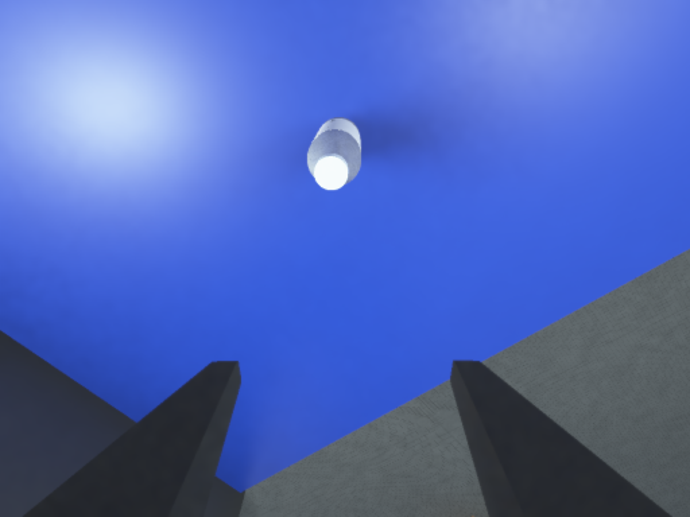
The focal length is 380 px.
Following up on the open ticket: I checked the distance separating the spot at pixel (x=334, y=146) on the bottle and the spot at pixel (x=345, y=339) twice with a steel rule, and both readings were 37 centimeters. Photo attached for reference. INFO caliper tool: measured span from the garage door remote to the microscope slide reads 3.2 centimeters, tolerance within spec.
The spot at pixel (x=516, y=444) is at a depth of 7 centimeters.
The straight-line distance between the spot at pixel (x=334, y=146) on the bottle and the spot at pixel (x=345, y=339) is 37 centimeters.
